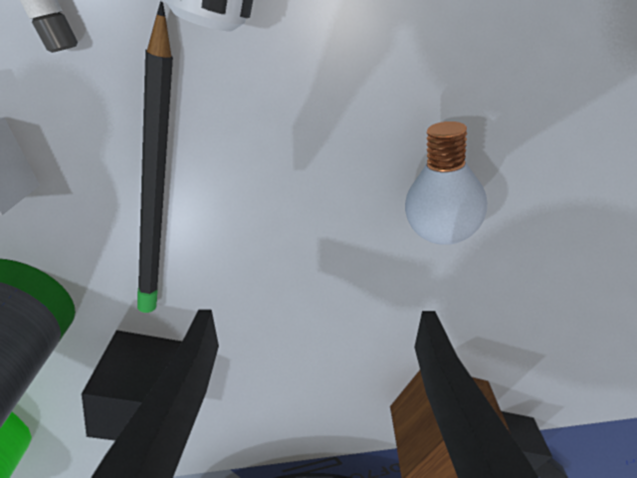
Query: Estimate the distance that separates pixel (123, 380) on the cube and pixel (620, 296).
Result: ~10.2 inches
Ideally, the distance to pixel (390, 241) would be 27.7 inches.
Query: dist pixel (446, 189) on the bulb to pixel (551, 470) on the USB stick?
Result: ~10.9 inches
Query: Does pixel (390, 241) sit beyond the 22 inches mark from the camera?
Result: no
